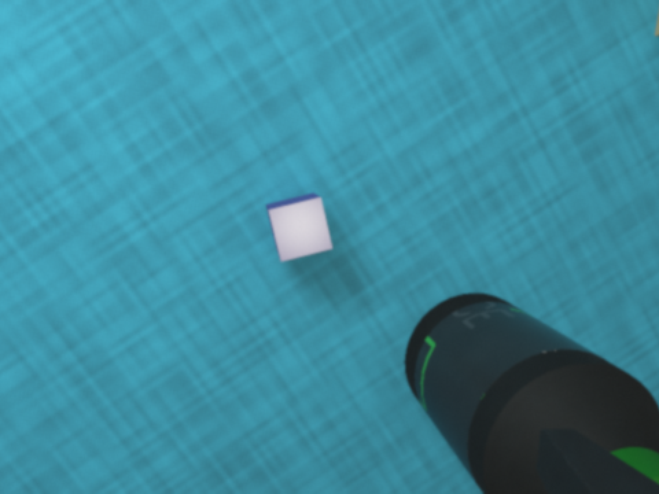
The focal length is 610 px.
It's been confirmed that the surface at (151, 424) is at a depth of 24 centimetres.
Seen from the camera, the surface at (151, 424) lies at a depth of 24 centimetres.
